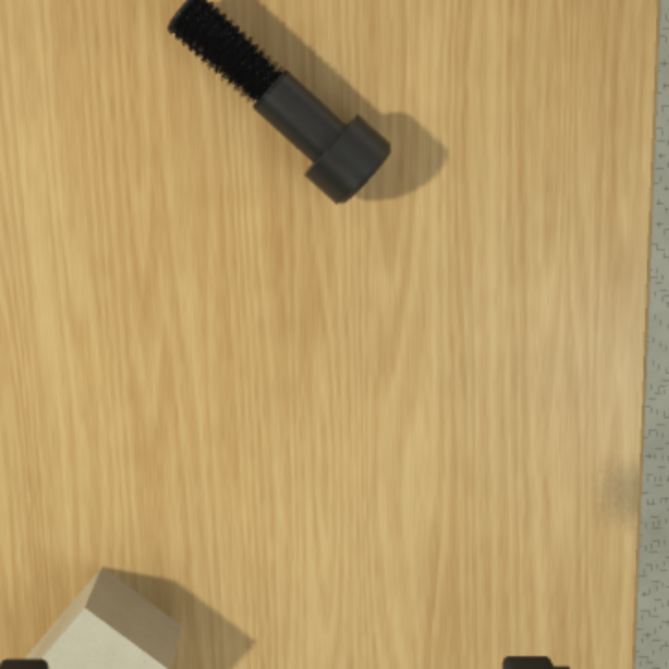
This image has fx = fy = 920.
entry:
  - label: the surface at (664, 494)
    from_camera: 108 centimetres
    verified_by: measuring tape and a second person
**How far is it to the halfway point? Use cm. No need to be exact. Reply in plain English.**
That comes to 54 centimetres.

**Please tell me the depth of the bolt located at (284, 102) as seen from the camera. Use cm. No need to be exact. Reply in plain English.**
22 centimetres.

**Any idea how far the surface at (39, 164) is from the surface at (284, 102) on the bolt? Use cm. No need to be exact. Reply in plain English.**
Straight line: 7 centimetres.

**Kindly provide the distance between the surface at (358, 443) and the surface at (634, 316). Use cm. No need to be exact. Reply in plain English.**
It comes to 8 centimetres.

